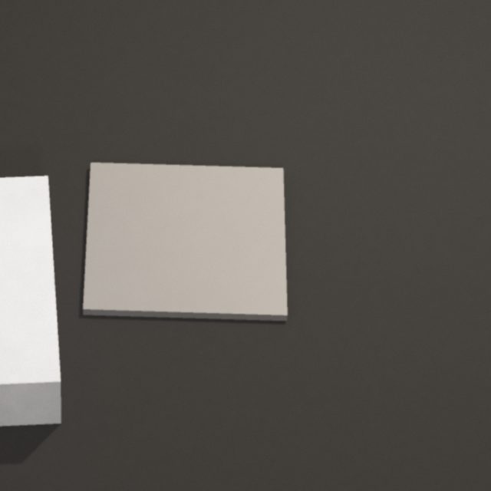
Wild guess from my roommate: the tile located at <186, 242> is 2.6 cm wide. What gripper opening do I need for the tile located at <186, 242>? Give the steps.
Distance ≈ 115.8 cm
Edge pixels: (86, 238), (284, 244)
Apparent span = √((284 - 86)² + (244 - 238)²) = 198 px
Focal length ≈ 2230 px
Real span = distance × apparent span / focal length = 115.8 × 198 / 2230 = 10.3 cm
